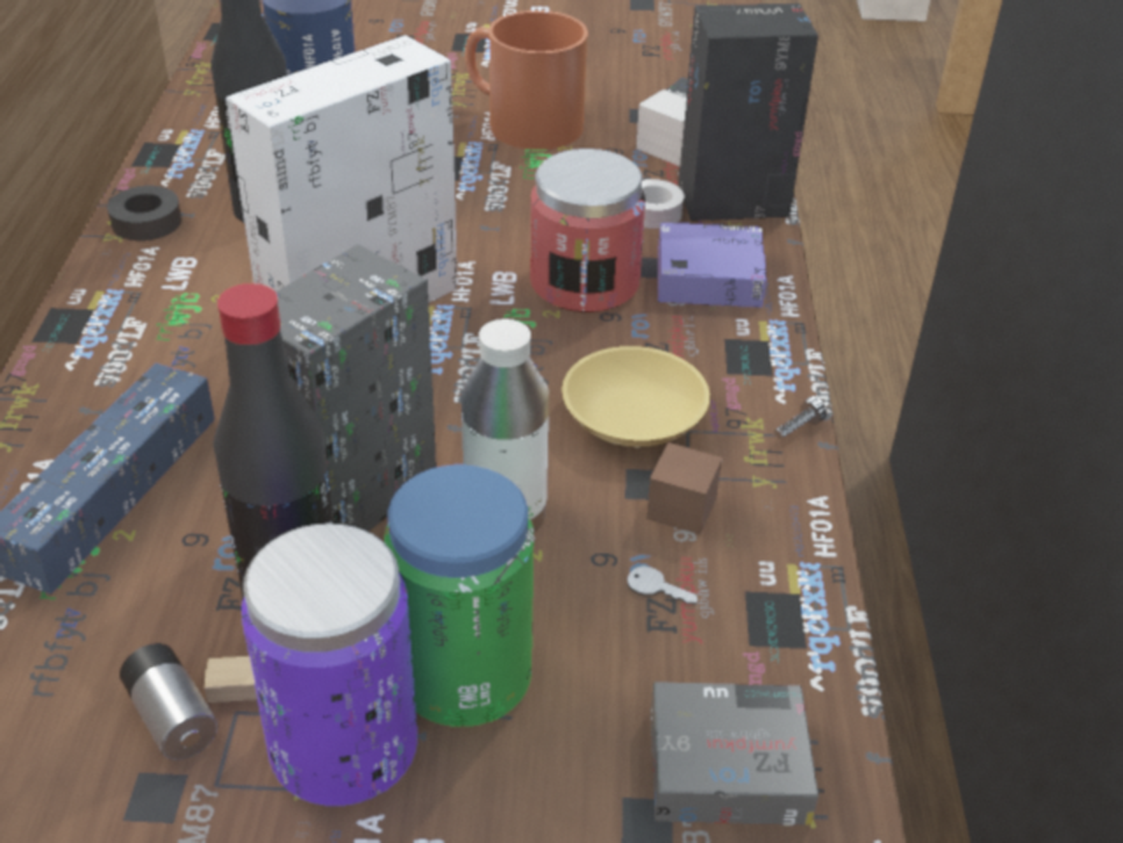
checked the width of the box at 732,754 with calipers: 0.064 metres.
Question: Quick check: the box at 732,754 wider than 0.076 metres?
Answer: no

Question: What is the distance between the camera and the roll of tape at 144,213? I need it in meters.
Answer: 0.854

